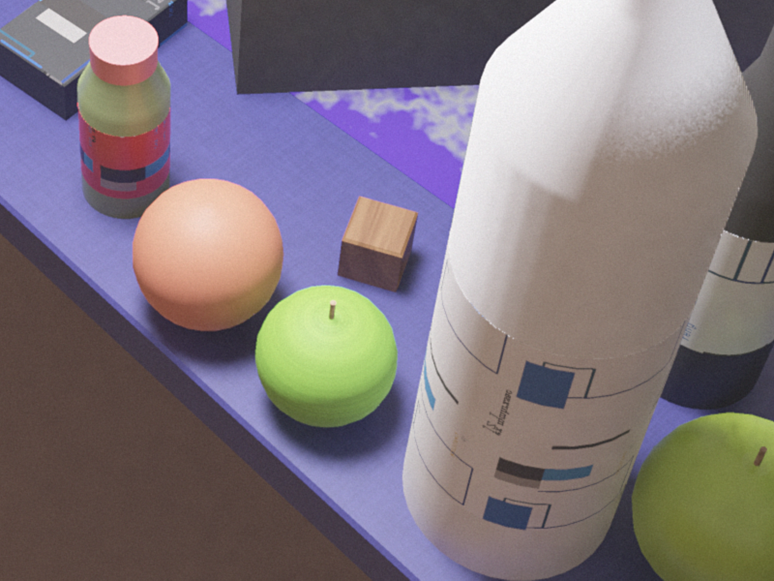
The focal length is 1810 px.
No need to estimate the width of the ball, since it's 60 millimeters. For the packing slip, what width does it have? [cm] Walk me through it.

True size = 6.0 cm (as stated)
No estimate is needed, so the answer is 6.0 cm.
